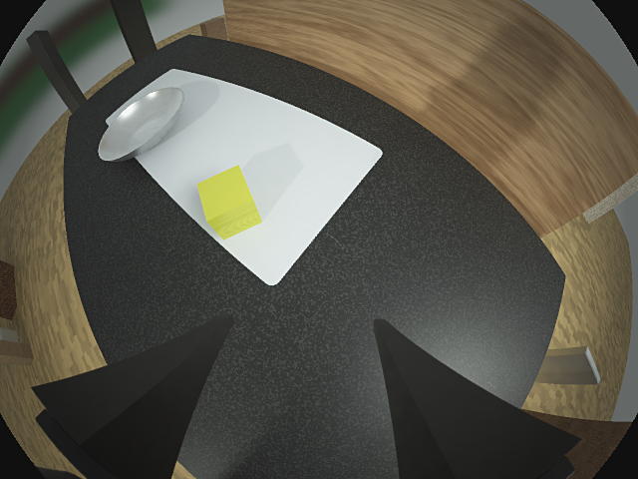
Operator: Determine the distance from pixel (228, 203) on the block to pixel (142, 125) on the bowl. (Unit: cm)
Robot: 31.7 cm
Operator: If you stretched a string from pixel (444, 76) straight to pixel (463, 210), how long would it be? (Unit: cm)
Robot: 32.6 cm
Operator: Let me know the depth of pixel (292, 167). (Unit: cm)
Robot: 25.6 cm
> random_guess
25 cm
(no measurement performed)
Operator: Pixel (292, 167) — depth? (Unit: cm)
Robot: 25.6 cm
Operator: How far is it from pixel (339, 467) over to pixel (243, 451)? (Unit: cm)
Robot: 9.5 cm
